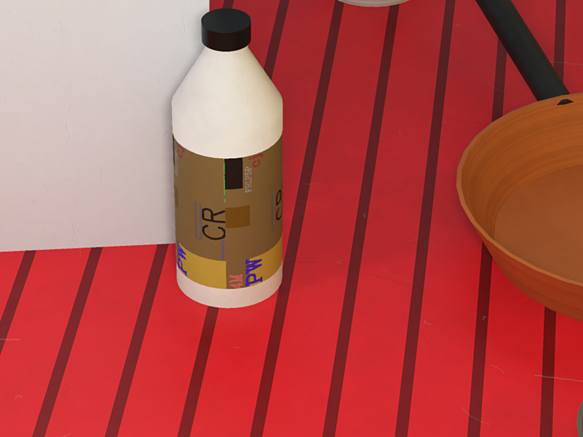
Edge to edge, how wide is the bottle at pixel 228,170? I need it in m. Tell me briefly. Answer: Something like 0.07 m.
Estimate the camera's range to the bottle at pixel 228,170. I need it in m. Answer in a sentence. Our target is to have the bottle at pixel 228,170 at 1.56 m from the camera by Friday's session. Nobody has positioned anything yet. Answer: The bottle at pixel 228,170 sits about 1.43 m away.
